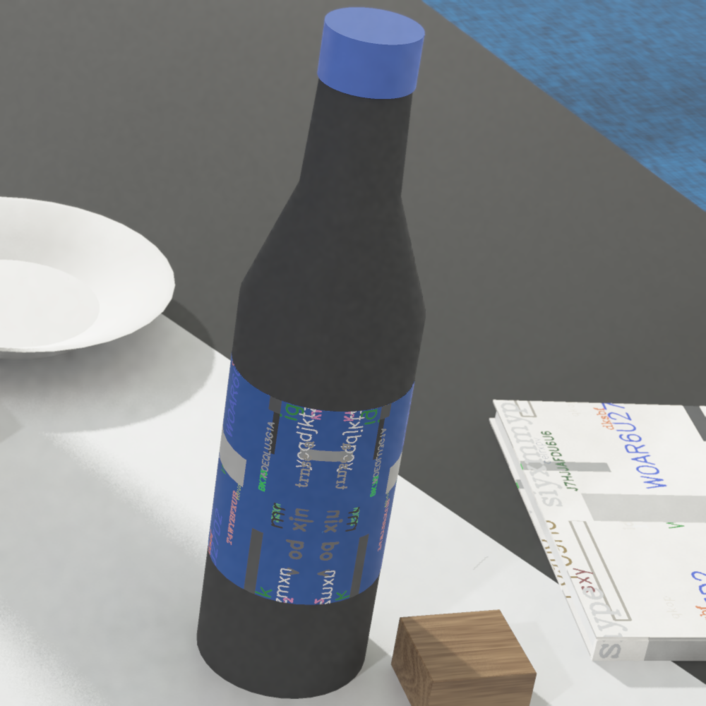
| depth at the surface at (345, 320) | 60.6 cm |
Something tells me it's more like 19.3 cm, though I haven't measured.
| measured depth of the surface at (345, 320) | 60.6 cm |
